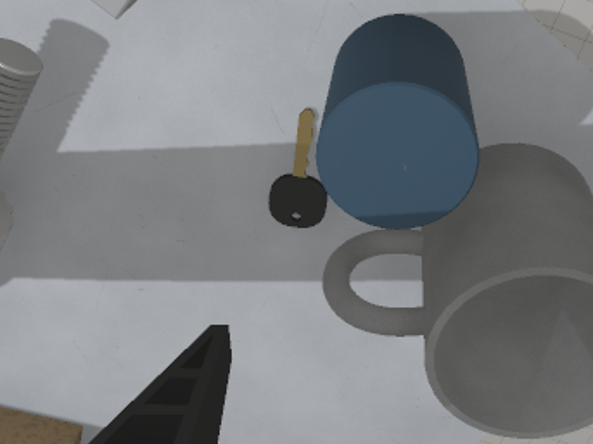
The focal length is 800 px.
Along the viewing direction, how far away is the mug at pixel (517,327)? 31.6 cm
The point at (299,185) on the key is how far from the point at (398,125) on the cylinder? 9.6 cm
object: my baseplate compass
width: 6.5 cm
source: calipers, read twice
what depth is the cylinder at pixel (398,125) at 23.4 cm
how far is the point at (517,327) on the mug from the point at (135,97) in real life 17.7 cm
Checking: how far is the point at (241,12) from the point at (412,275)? 13.2 cm
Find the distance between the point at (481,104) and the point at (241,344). 15.9 cm
